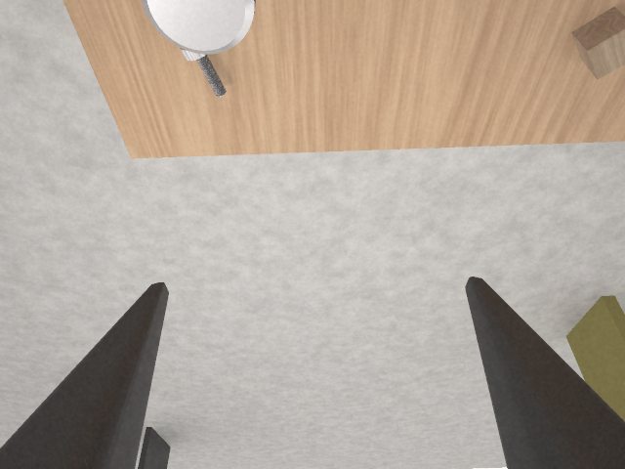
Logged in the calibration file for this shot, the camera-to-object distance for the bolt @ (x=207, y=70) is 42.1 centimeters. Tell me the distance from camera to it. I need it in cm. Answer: 42.1 centimeters.
